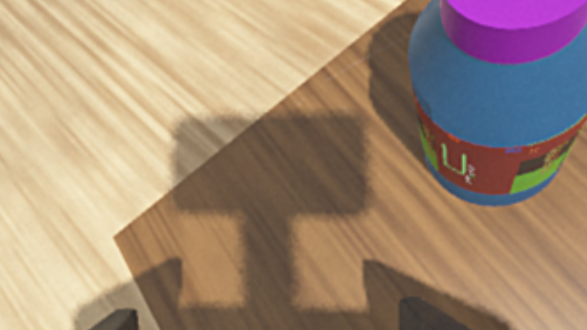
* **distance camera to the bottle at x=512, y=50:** 10 cm
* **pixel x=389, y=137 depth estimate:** 20 cm
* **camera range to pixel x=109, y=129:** 24 cm
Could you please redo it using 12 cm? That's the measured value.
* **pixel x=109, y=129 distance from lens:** 12 cm
